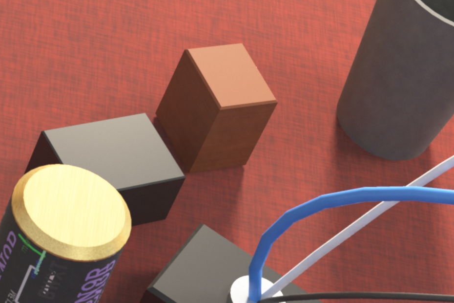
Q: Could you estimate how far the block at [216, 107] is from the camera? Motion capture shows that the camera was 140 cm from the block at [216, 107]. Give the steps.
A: Distance ≈ 140.0 cm (given)
Answer: 140.0 cm
